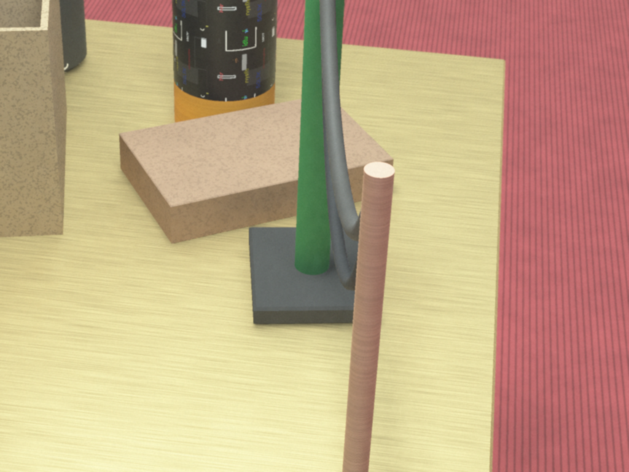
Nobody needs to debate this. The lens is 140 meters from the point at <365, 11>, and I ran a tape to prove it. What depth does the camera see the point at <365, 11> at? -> That 140 meters doesn't fit this picture. I'd estimate 3.233 meters.
